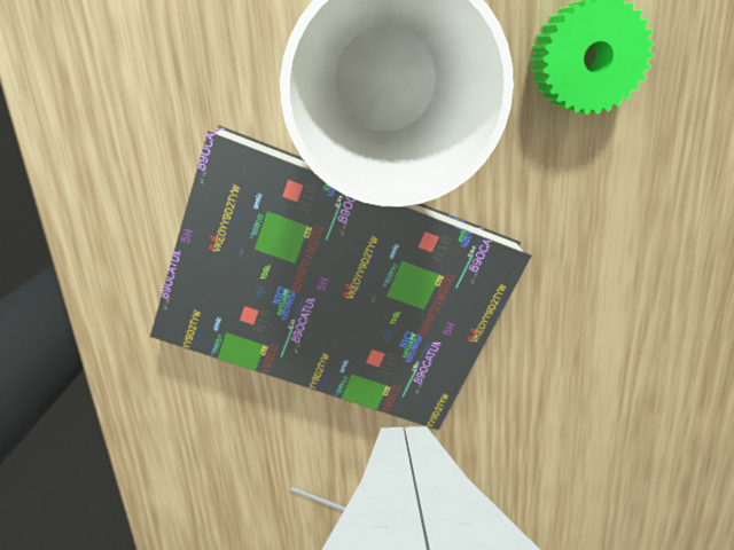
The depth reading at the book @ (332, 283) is 29 centimetres.
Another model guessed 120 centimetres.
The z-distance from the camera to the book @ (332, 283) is 29 centimetres.
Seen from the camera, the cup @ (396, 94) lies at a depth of 27 centimetres.
